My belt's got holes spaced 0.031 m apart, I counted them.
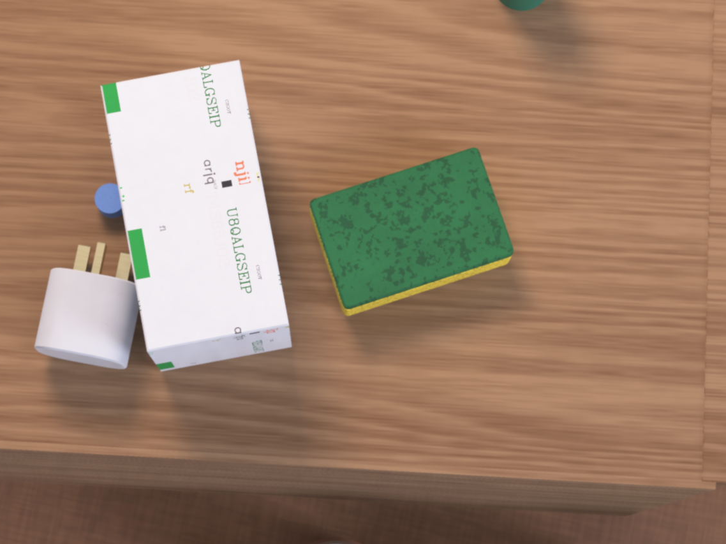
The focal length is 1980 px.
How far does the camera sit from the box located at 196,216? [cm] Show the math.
Real size ≈ 14.6 cm
Endpoints: (169, 72), (221, 359)
Apparent size = √((221 − 169)² + (359 − 72)²) = 292 px
Distance from the camera = focal length × real size ÷ apparent size = 1980 × 14.6 ÷ 292 = 99.0 cm
